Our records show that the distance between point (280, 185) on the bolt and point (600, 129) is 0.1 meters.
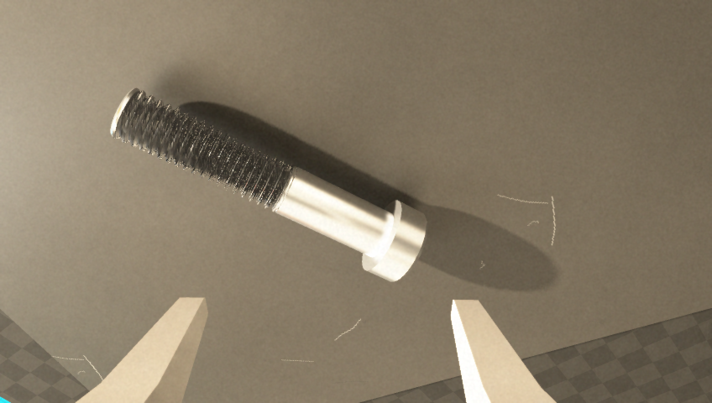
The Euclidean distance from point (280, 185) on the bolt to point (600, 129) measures 0.1 meters.
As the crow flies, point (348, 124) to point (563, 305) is 0.111 meters.
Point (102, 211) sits 0.17 meters from the camera.
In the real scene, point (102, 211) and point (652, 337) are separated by 0.217 meters, point to point.
